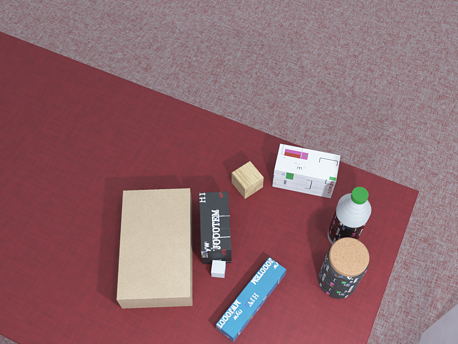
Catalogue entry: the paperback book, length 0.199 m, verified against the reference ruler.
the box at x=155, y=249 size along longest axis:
0.241 m.
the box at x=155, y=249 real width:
0.145 m.
